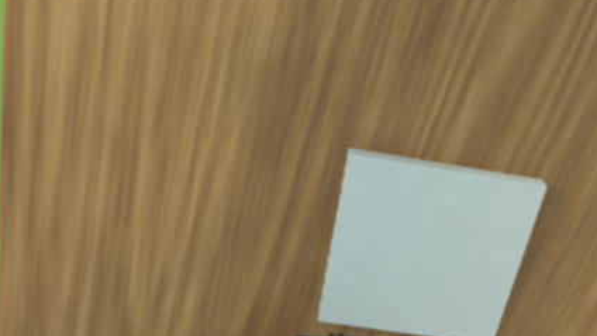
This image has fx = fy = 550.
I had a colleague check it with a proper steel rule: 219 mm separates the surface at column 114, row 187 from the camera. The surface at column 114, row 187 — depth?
219 mm
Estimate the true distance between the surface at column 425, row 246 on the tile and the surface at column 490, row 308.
~41 mm
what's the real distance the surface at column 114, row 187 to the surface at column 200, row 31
~71 mm
